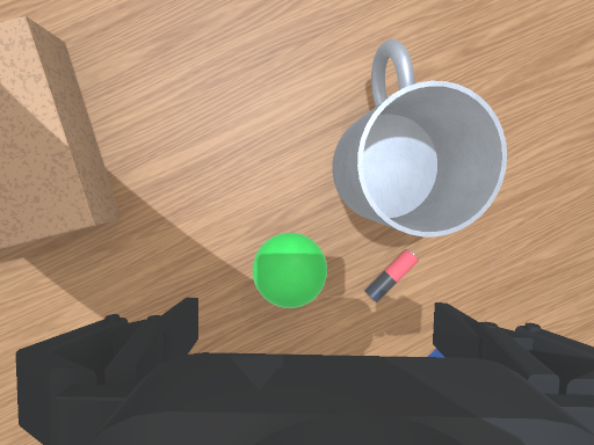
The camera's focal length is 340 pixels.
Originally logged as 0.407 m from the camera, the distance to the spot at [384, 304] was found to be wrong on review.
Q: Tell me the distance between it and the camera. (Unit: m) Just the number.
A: 0.297
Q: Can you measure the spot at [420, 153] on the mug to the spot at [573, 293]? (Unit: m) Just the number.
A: 0.196
